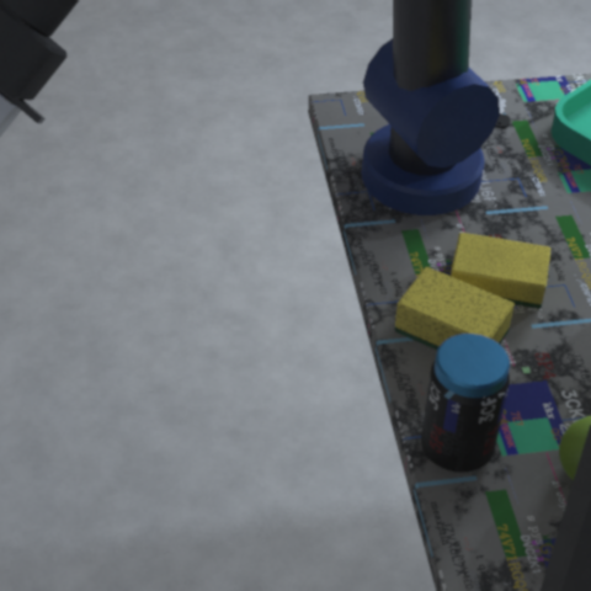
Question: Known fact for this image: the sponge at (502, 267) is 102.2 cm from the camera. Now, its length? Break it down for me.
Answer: Distance ≈ 102.2 cm, as given
Endpoints: (454, 262), (546, 278)
Span in the image = √((546 - 454)² + (278 - 262)²) = 93 px
Focal length ≈ 1220 px
True span = distance · span in the image / focal length = 102.2 · 93 / 1220 = 7.8 cm
